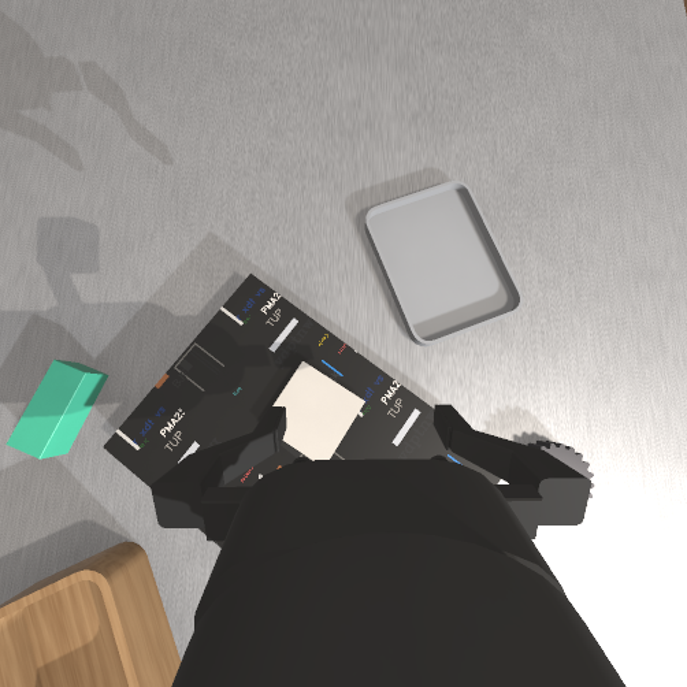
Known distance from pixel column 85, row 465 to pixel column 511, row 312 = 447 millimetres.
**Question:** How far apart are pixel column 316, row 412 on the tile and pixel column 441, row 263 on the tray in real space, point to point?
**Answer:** 208 millimetres

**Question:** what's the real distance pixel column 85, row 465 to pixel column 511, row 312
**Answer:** 447 millimetres

